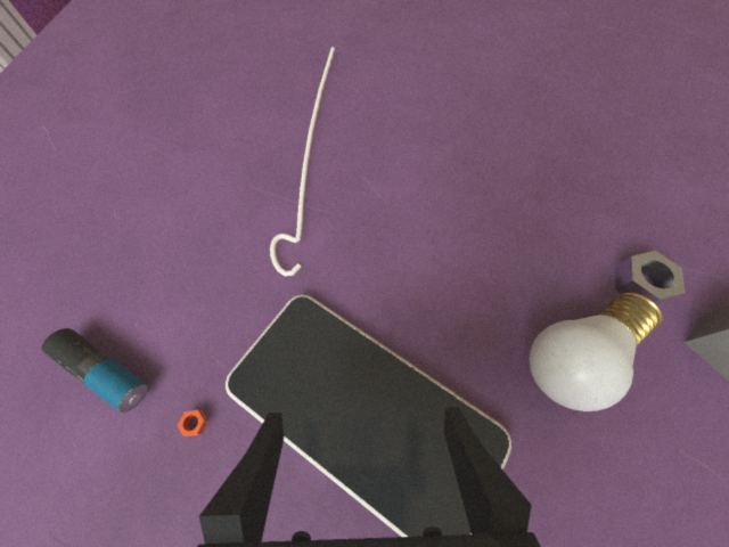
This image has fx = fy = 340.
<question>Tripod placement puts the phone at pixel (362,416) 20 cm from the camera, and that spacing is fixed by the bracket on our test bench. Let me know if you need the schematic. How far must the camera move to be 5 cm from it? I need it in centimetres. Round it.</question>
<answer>15 cm</answer>
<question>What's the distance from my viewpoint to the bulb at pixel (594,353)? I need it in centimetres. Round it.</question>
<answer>Around 18 cm</answer>
